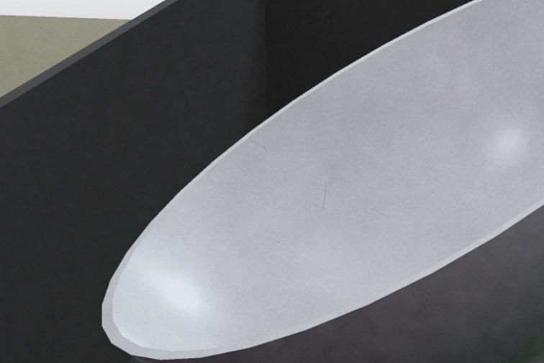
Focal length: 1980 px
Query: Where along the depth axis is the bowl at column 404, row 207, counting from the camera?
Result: about 0.546 m
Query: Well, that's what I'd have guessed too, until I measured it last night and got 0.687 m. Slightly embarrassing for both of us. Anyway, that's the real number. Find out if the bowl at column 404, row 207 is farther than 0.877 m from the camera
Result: nope
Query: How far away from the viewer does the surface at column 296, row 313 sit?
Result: about 0.66 m
